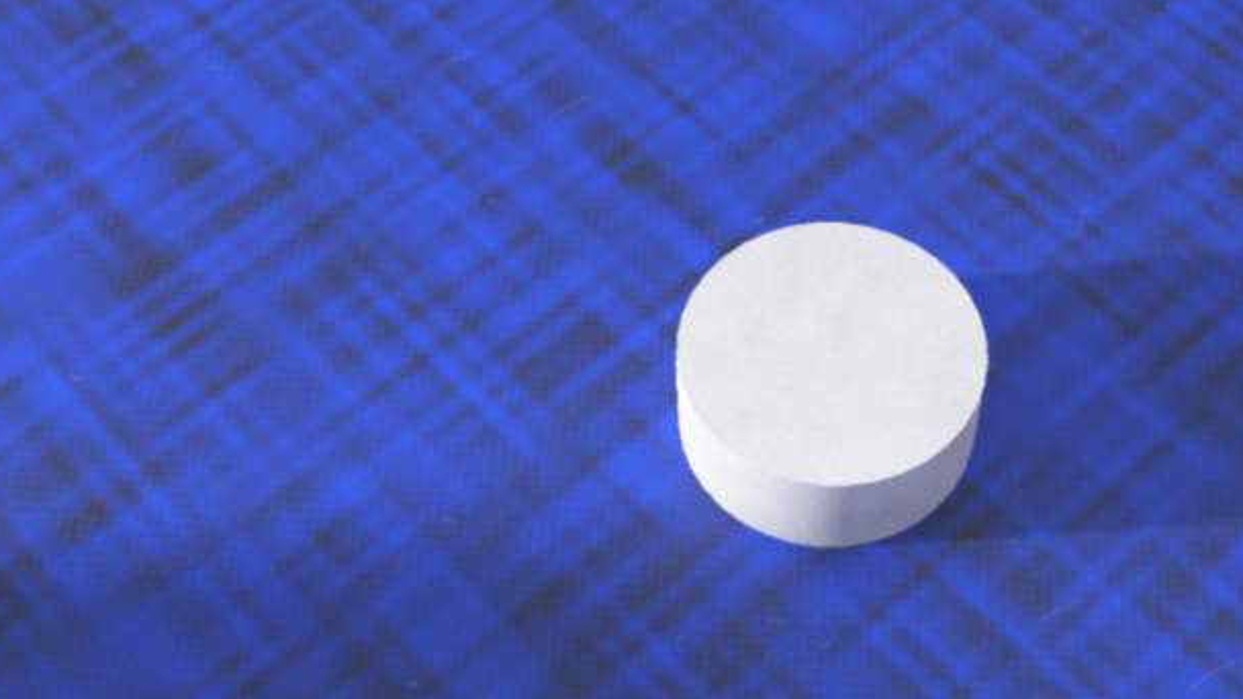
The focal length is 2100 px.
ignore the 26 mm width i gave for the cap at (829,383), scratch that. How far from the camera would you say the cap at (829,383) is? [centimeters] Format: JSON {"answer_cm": 35.1}
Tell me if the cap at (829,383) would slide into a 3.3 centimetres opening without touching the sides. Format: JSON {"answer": false}
